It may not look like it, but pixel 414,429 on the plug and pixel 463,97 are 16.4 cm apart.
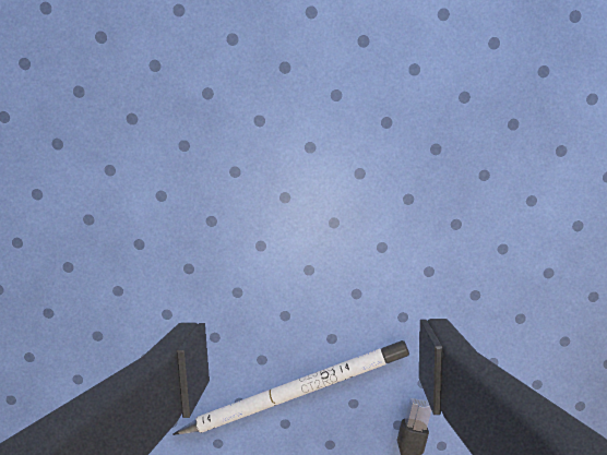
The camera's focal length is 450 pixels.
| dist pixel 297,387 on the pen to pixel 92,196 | 13.8 cm |
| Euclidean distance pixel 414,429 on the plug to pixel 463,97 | 16.4 cm |
